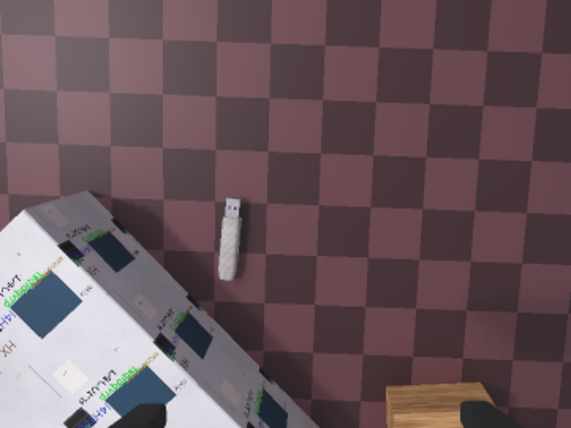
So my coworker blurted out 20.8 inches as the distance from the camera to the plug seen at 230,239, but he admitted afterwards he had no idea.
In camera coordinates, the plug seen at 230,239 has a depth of 12.1 inches.
